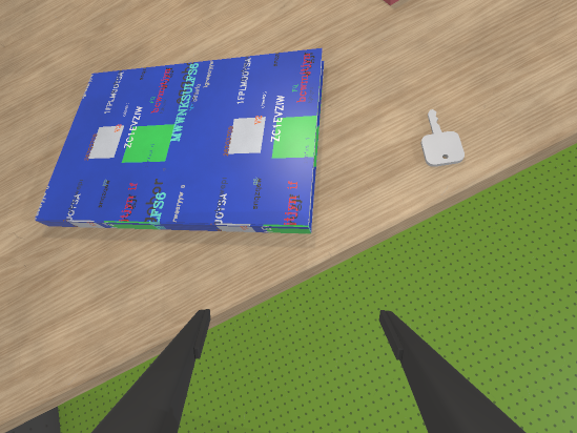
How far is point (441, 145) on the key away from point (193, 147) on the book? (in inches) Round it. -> ~8 inches
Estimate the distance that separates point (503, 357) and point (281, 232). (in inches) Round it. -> My estimate is 35 inches.
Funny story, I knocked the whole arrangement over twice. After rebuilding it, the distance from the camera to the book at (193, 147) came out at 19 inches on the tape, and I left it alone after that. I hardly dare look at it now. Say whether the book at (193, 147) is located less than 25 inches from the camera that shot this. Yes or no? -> yes
